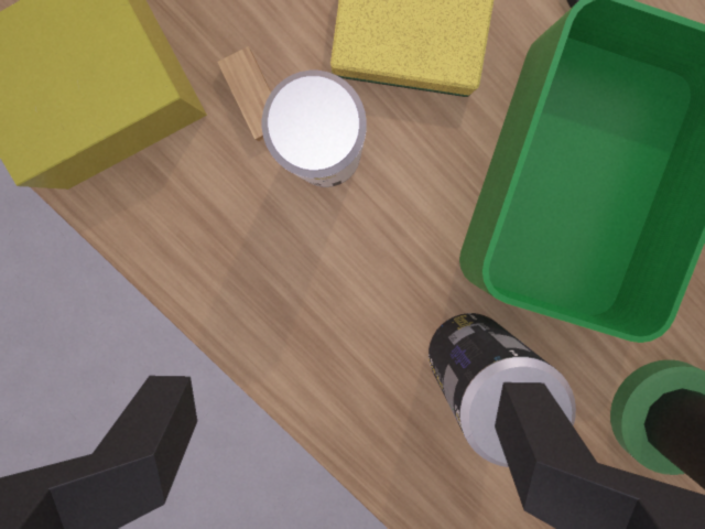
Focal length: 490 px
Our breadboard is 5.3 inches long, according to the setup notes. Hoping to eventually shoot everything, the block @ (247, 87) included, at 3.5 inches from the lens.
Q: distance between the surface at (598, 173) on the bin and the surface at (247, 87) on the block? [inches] 10.8 inches
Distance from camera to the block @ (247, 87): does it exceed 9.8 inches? yes
